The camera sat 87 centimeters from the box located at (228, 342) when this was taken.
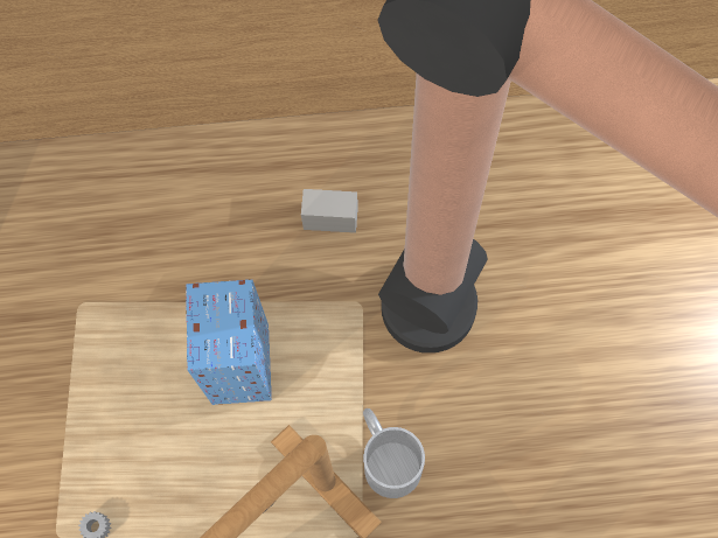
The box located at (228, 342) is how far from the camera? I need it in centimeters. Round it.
87 centimeters
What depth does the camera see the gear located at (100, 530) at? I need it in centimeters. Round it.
94 centimeters
